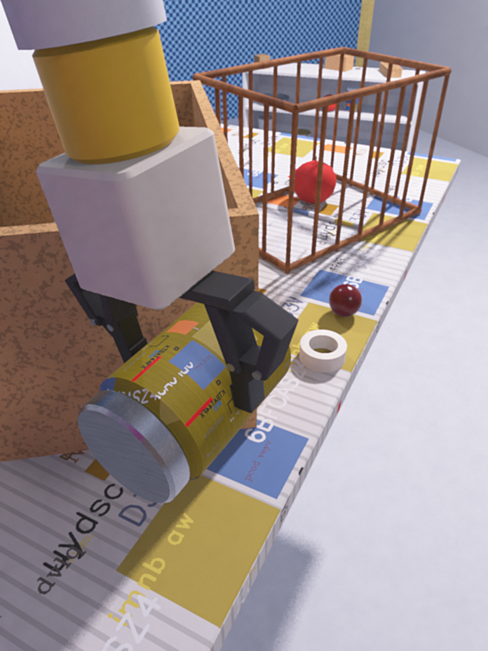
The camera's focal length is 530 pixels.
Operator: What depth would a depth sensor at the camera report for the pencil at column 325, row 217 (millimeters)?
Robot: 844 millimeters
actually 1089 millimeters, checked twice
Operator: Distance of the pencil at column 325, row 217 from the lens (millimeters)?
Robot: 1089 millimeters
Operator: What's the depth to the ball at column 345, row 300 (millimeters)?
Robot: 794 millimeters
